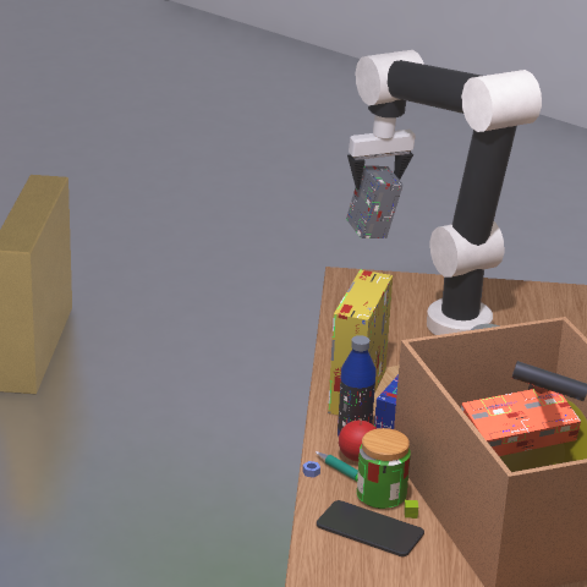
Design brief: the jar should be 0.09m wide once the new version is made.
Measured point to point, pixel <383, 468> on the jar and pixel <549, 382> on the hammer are 0.33m apart.
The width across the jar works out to 0.08m.
